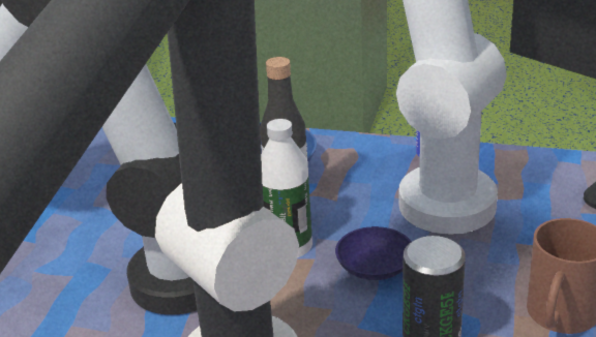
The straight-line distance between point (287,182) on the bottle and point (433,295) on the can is 9.7 in.
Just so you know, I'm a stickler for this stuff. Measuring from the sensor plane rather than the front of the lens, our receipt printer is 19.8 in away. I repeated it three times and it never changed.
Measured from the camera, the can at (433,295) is 36.4 in away.
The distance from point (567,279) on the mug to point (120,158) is 20.1 in.
